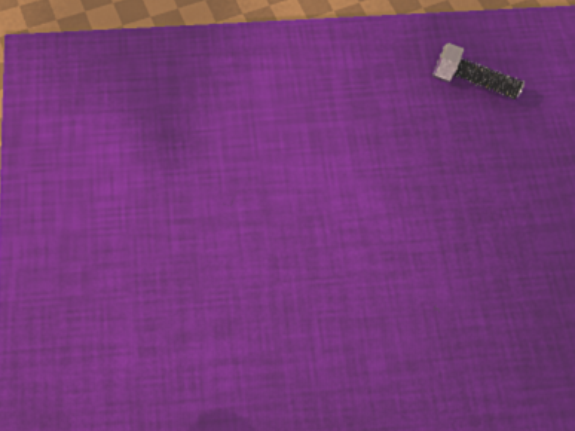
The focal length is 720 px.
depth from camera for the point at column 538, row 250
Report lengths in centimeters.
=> 32cm
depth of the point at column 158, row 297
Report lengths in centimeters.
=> 29.4cm
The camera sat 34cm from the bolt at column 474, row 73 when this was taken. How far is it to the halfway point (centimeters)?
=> 17cm
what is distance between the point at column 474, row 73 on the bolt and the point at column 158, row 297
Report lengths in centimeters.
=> 17.7cm
